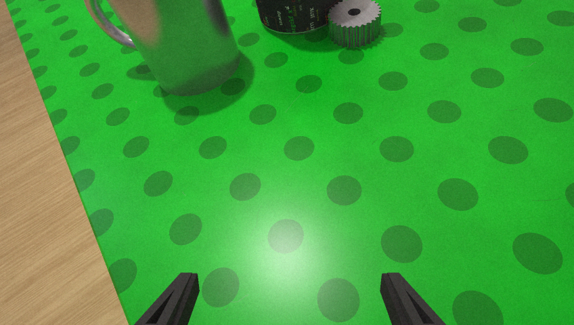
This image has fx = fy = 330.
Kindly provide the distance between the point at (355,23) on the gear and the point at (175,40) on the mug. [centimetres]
12.6
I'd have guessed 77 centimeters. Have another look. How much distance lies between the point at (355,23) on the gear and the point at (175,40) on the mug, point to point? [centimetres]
12.6
